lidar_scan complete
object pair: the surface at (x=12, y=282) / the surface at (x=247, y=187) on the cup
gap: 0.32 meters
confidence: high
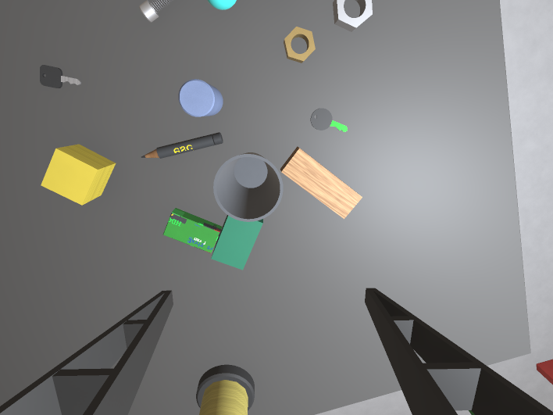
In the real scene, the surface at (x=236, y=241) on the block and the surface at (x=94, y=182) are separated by 0.161 meters, point to point.
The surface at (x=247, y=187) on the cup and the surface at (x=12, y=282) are 0.32 meters apart.
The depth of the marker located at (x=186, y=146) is 0.36 meters.
